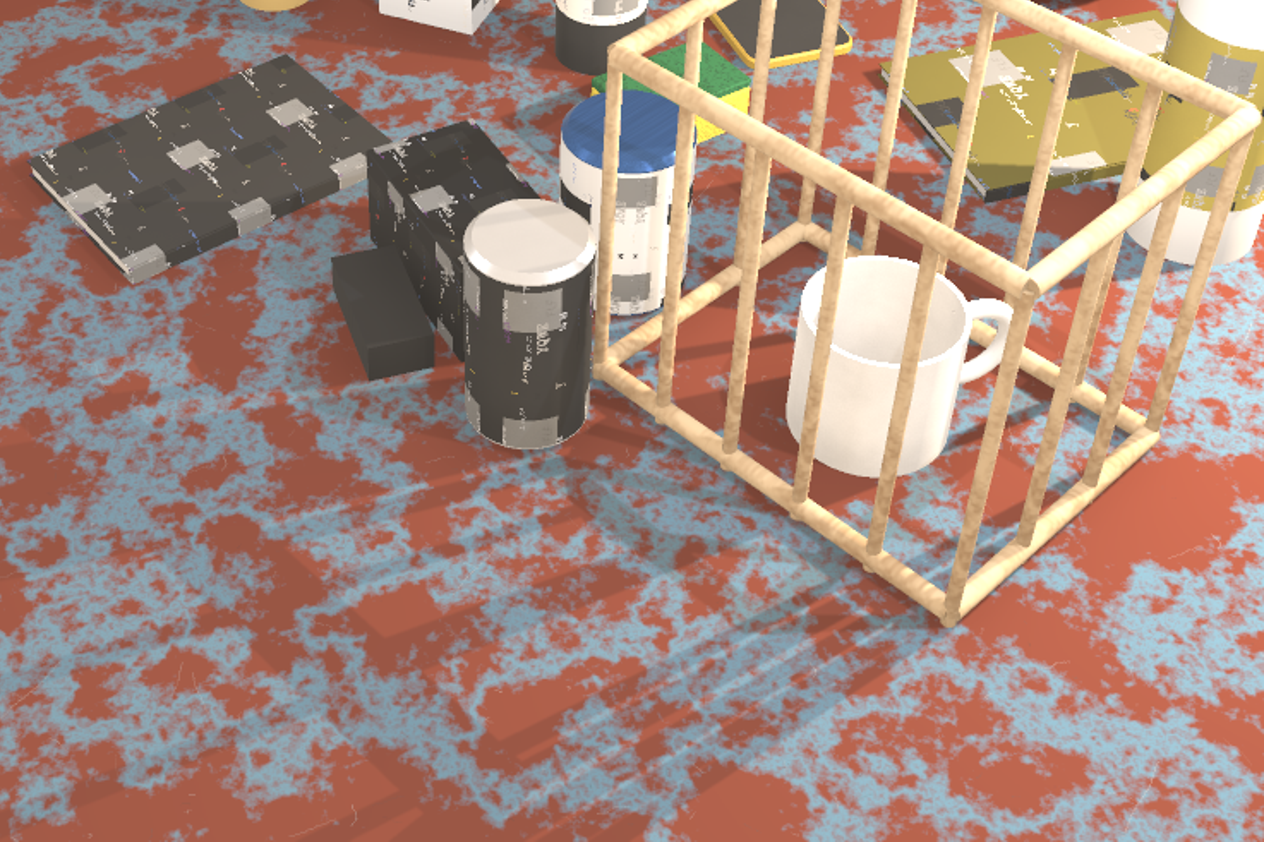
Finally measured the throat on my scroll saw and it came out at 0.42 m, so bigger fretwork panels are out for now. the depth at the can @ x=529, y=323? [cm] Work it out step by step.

Real span ≈ 13.2 cm
Opposite edges: (529, 199), (529, 448)
Span in the image = 448 - 199 = 249 px
Focal length ≈ 1900 px
Distance = focal length · real span / span in the image = 1900 · 13.2 / 249 = 100.7 cm
